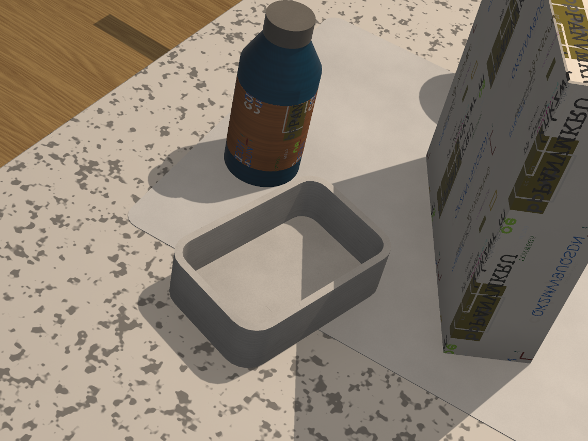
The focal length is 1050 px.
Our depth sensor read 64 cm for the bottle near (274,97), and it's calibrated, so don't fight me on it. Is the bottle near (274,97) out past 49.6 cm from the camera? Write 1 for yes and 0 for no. 1
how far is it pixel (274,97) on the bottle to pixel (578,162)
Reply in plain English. I get 20.4 cm.
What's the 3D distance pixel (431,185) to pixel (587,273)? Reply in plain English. 11.8 cm
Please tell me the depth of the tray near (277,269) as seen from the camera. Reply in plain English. The camera is 64.6 cm from the tray near (277,269).
